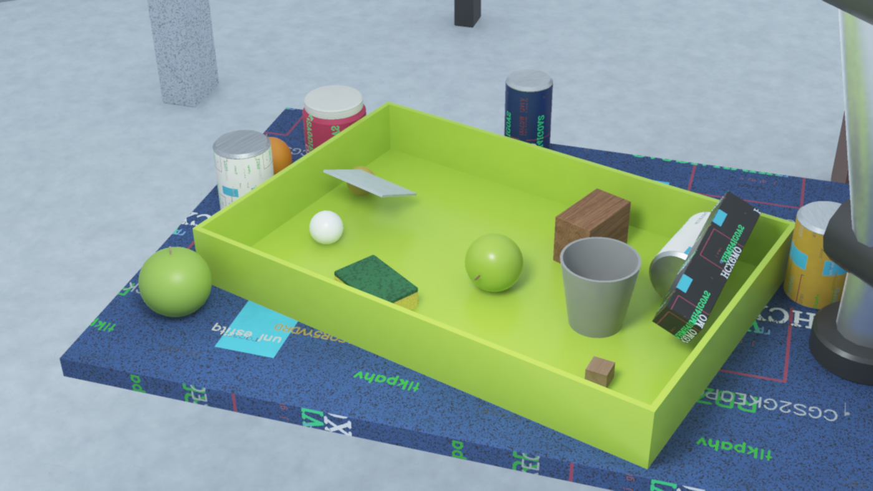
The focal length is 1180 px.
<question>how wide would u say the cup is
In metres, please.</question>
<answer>Around 0.08 meters</answer>
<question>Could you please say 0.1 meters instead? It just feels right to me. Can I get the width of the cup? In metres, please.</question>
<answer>Around 0.08 meters</answer>
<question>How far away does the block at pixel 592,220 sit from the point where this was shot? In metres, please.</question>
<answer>Around 1.42 meters</answer>
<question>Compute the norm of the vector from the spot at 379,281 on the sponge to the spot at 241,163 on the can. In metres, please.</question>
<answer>Around 0.25 meters</answer>
